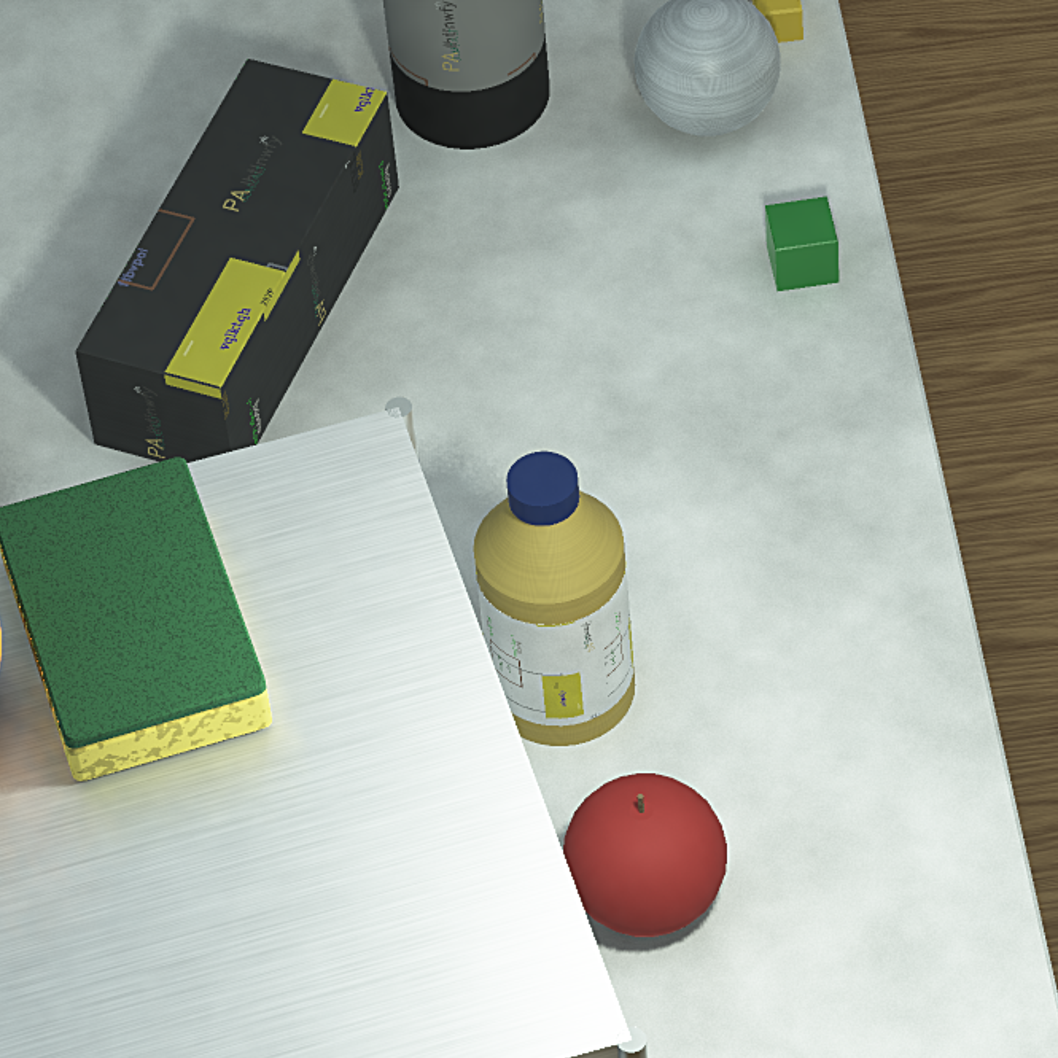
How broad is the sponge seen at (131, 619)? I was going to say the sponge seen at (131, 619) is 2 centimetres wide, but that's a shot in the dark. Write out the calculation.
Distance ≈ 174.5 cm
Opposite edges: (33, 649), (231, 585)
Apparent size = √((231 − 33)² + (649 − 585)²) = 208 px
Focal length ≈ 4850 px
True size = distance × apparent size ÷ focal length = 174.5 × 208 ÷ 4850 = 7.5 cm
